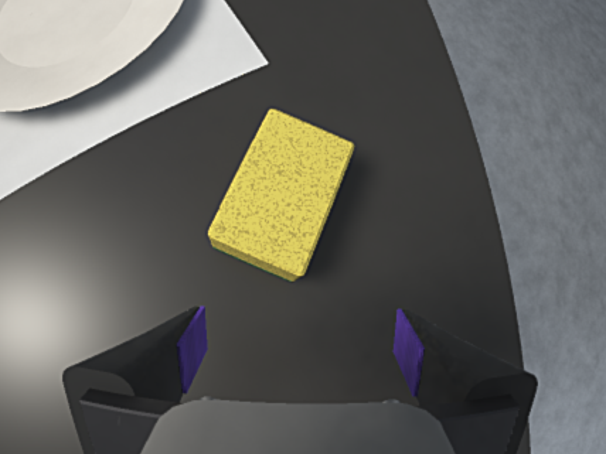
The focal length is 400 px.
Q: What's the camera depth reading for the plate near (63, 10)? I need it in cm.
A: 26.8
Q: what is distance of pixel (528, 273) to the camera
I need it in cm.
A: 100.3
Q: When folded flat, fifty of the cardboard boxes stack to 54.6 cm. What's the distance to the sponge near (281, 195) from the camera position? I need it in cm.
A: 22.4
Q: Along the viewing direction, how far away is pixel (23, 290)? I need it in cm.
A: 22.2
